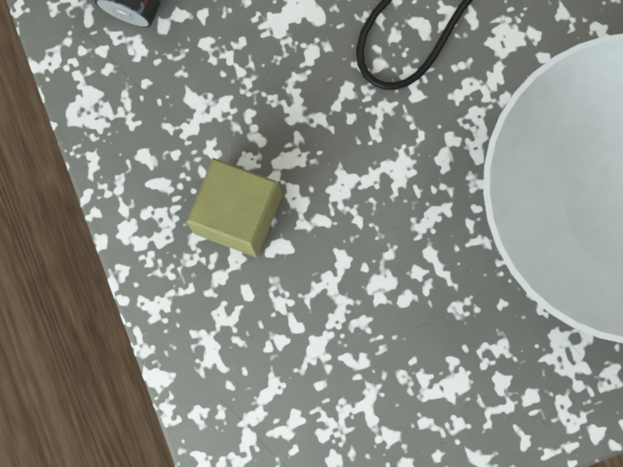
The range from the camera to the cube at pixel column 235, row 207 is 756mm.
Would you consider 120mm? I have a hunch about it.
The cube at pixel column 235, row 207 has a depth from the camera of 756mm.
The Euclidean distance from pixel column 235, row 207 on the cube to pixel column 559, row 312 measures 171mm.
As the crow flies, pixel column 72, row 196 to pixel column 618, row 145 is 994mm.
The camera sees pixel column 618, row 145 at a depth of 786mm.
